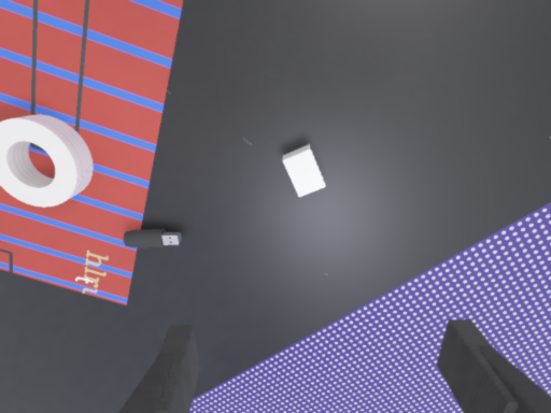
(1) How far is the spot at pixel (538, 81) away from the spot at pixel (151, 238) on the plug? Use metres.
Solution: 0.275 meters
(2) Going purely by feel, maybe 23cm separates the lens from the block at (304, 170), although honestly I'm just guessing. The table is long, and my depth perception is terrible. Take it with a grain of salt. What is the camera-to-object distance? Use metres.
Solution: 0.209 meters
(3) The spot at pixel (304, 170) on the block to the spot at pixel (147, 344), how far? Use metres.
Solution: 0.223 meters
